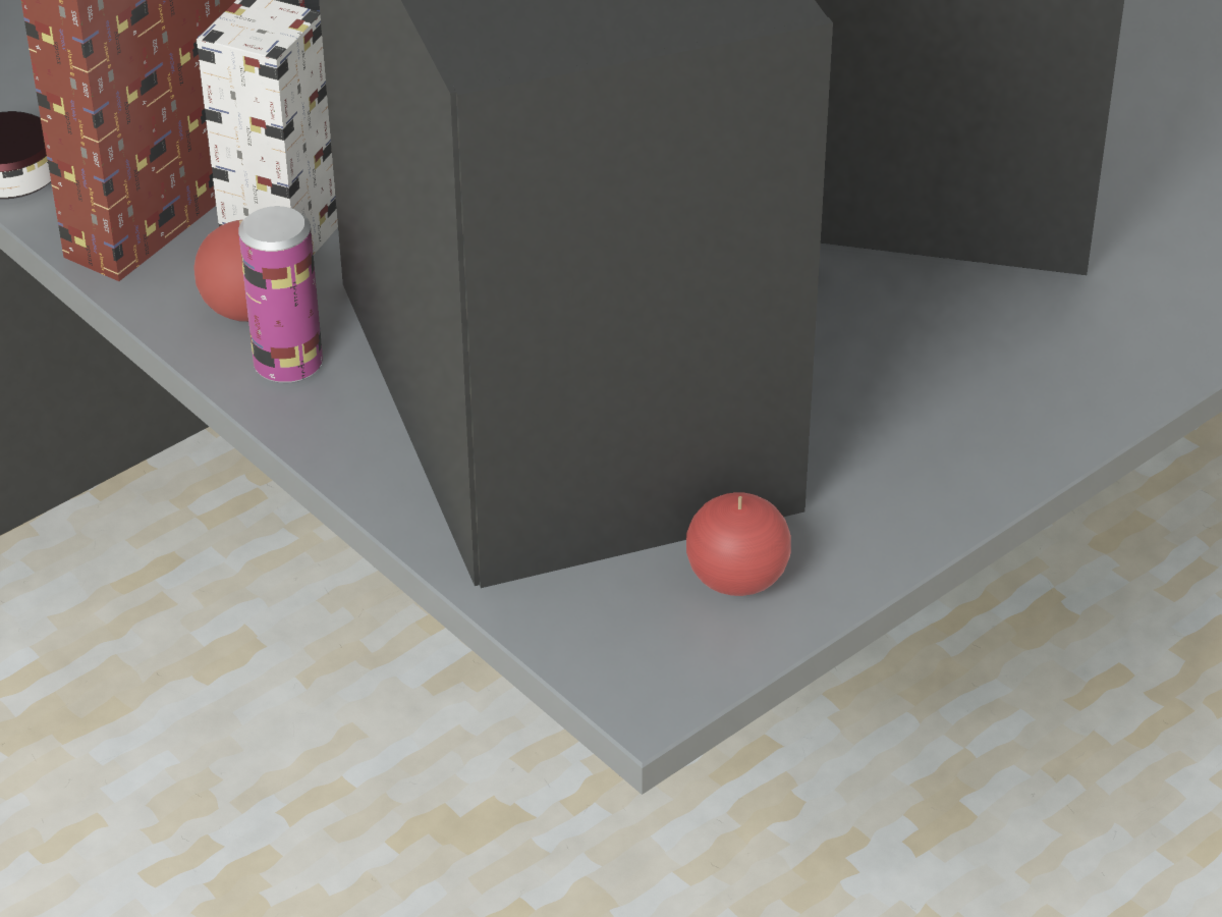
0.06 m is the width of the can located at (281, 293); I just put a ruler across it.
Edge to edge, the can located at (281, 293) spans 0.06 m.
